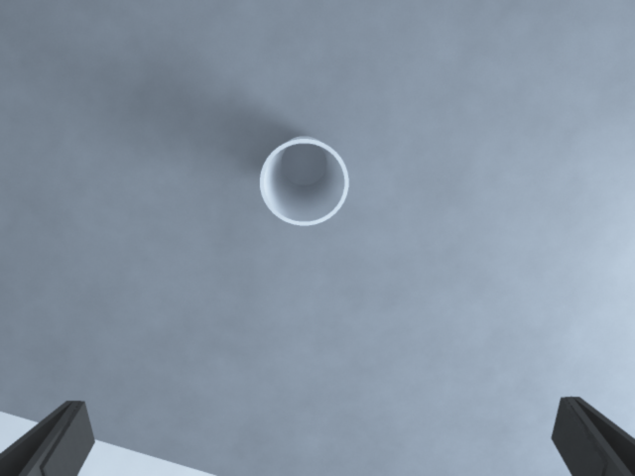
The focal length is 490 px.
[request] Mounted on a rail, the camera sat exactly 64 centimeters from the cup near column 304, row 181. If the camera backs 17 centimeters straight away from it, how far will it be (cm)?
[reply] 81
